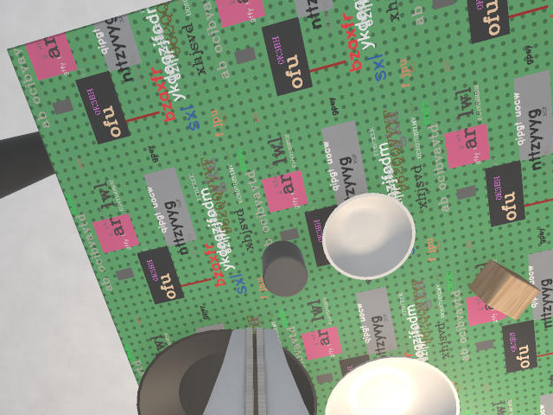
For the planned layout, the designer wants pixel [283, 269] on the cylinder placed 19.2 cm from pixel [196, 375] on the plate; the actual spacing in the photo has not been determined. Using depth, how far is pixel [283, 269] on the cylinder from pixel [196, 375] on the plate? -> approximately 17.1 cm
